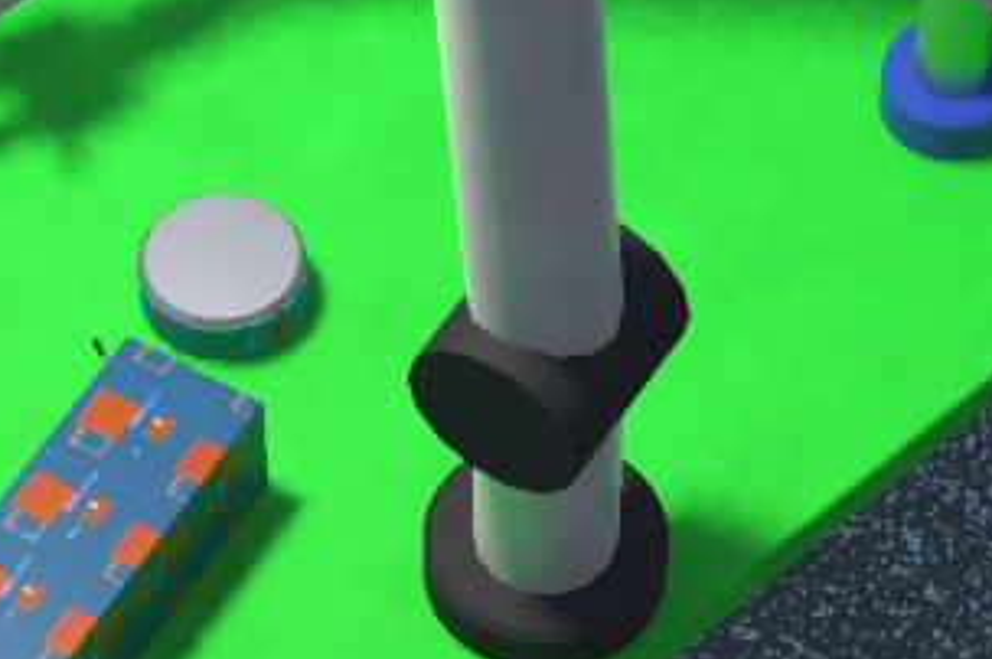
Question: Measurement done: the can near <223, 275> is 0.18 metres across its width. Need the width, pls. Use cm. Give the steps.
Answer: True size: about 18.0 cm (as stated)
Answer: 18.0 cm
